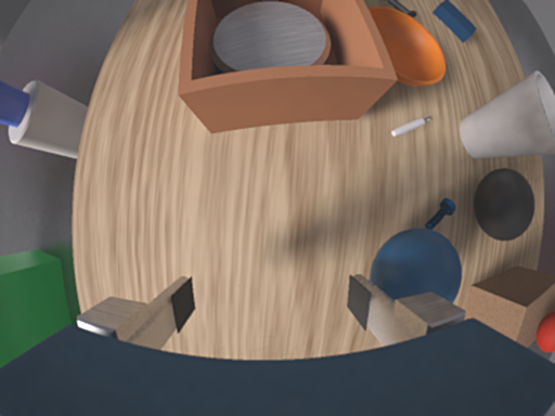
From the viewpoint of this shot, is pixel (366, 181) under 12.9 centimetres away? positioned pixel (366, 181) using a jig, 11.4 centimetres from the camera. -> Yes
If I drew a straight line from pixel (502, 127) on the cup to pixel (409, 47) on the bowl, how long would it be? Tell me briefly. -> It comes to 8.4 centimetres.
